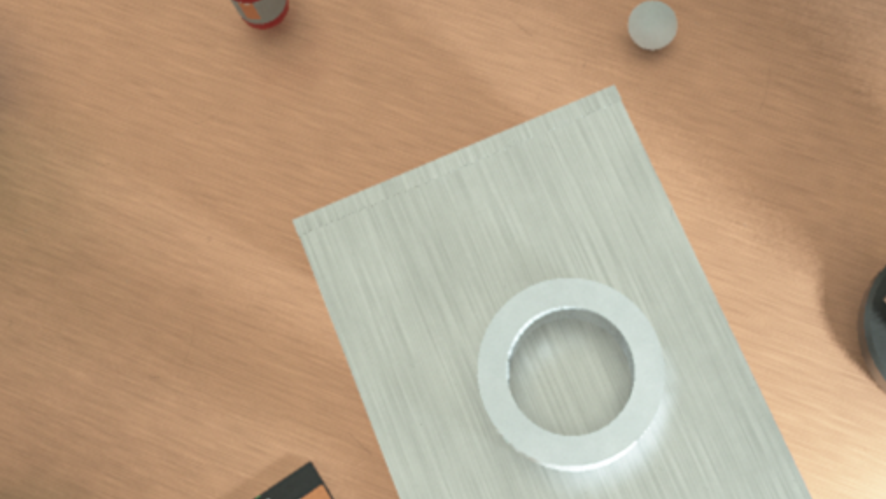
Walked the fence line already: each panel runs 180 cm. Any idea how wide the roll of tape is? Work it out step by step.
Depth ≈ 82.1 cm
Edges: (503, 306), (636, 439)
Size in pixels = √((636 - 503)² + (439 - 306)²) = 188 px
Focal length ≈ 1380 px
Actual size = depth × size in pixels / focal length = 82.1 × 188 / 1380 = 11.2 cm
